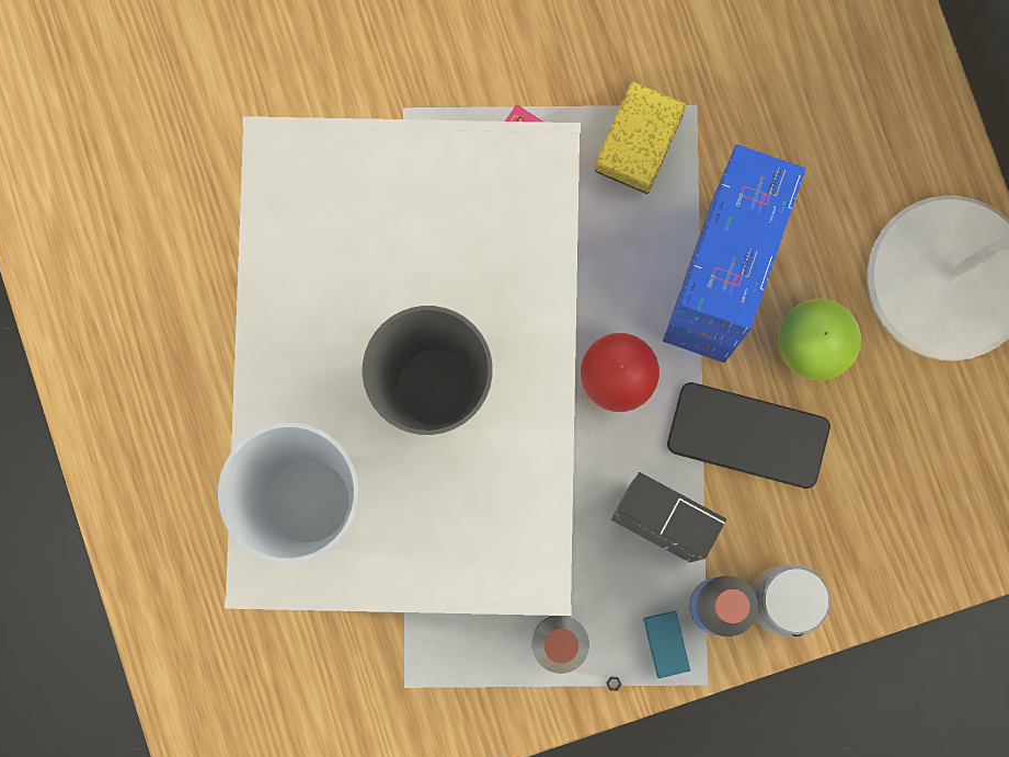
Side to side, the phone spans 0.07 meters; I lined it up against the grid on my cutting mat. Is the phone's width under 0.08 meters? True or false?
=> True
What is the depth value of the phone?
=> 1.72 meters
